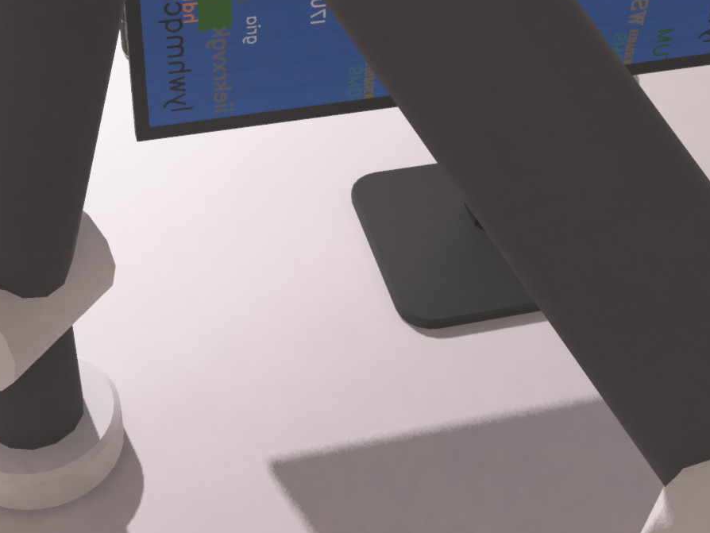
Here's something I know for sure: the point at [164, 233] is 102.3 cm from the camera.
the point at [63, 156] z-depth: 64.6 cm.
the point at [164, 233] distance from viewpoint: 102.3 cm.
